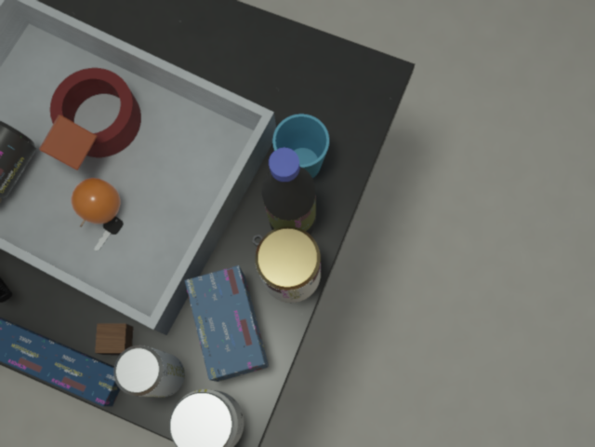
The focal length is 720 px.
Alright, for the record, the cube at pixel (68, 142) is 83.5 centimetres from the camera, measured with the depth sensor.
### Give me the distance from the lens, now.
83.5 centimetres.

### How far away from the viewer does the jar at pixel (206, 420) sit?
76 centimetres.

